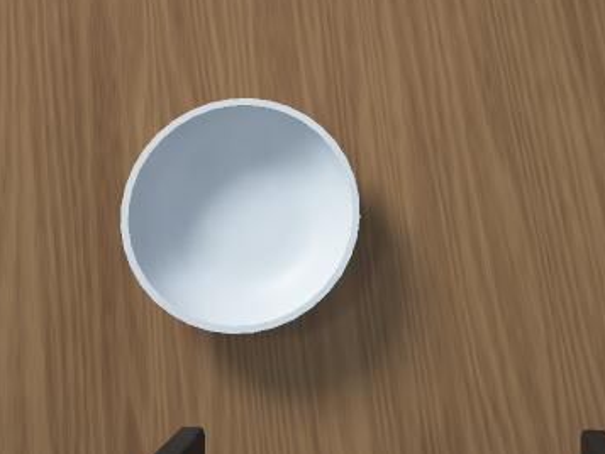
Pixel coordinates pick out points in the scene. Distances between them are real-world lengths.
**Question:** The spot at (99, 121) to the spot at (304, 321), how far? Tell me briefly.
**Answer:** Around 133 mm, point to point.

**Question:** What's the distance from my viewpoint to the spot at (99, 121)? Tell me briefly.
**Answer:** Estimated at 293 mm.

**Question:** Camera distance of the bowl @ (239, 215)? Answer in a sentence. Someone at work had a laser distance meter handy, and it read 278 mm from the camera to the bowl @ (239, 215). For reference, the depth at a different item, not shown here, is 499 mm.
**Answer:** The camera is 278 mm from the bowl @ (239, 215).

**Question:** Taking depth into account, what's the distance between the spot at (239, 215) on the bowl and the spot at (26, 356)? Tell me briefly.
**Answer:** Straight line: 108 mm.

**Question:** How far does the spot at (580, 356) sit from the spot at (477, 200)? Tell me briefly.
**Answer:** Straight line: 82 mm.

